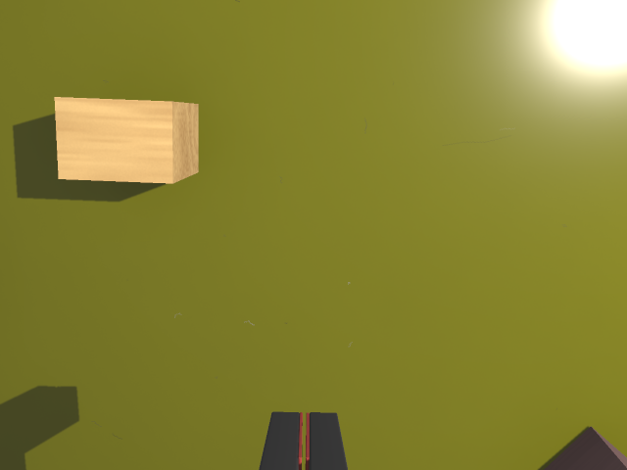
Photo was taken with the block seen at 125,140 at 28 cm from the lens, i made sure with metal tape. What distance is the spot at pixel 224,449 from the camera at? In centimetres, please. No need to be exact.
38 cm
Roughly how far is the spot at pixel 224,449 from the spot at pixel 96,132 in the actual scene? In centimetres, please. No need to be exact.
21 cm
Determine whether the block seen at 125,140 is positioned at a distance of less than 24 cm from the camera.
no
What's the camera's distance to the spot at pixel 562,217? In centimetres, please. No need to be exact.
34 cm
